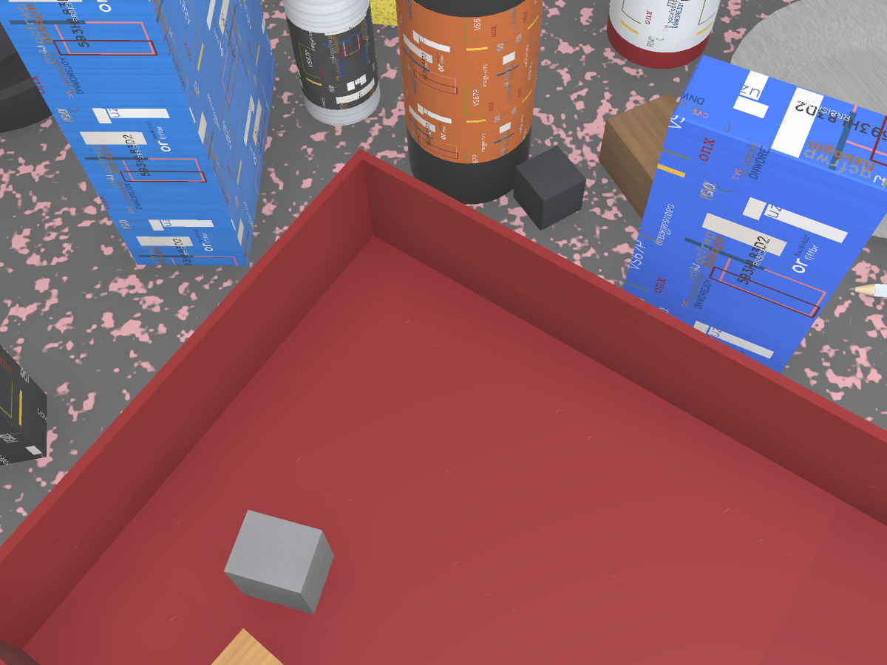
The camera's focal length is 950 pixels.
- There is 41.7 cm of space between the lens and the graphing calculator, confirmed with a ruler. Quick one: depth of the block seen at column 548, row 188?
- 55.3 cm
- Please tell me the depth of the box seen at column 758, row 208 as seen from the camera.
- 42.1 cm
